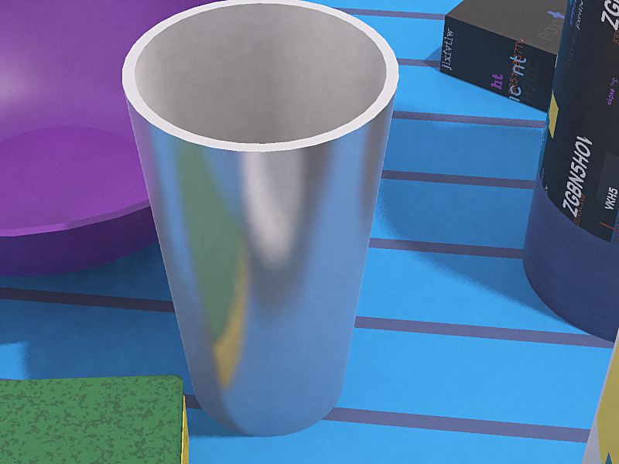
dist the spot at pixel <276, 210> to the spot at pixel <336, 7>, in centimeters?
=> 27.5
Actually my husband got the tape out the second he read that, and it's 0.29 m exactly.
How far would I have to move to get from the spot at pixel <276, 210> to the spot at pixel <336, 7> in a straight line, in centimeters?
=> 29
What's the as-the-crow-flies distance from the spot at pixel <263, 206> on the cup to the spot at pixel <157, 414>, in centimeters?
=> 7.8
